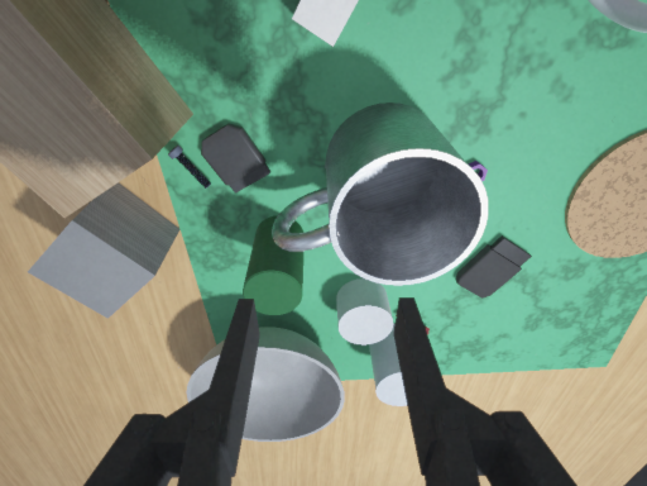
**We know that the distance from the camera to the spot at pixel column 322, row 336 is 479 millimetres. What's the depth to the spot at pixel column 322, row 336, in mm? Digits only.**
479

